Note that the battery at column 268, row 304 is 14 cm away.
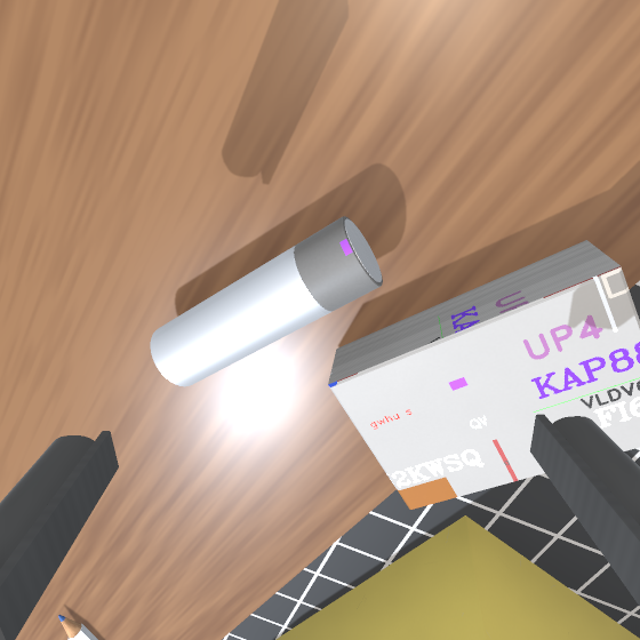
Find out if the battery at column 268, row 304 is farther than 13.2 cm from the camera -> yes
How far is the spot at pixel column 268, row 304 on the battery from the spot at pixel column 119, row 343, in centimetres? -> 8.3 cm
